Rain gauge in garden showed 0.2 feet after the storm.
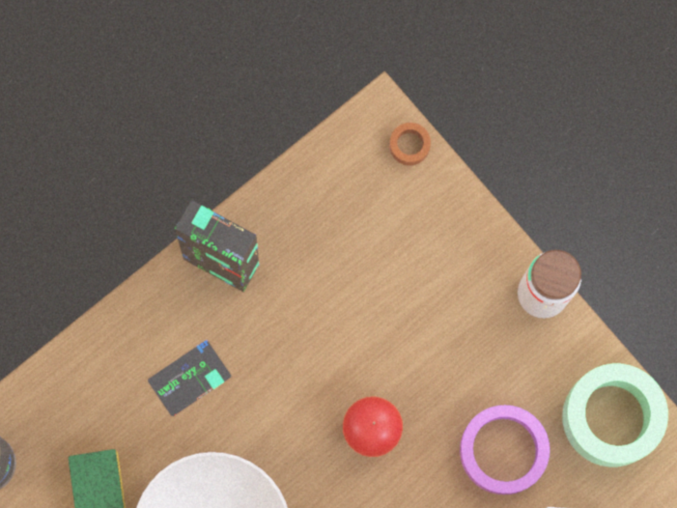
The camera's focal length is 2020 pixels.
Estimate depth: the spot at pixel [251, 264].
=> 7.6 feet
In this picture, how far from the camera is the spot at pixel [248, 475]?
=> 7.6 feet
